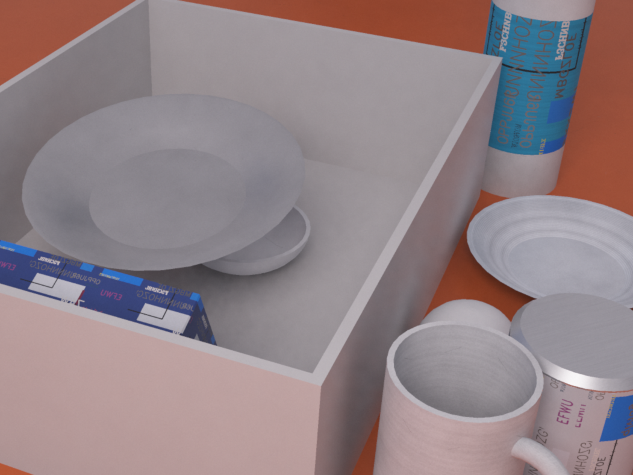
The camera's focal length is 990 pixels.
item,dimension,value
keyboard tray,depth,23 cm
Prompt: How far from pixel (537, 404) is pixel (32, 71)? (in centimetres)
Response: 42.5

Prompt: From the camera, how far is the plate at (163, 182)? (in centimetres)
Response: 66.1

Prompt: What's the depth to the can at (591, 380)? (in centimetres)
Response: 45.4

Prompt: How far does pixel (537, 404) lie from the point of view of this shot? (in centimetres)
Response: 43.8

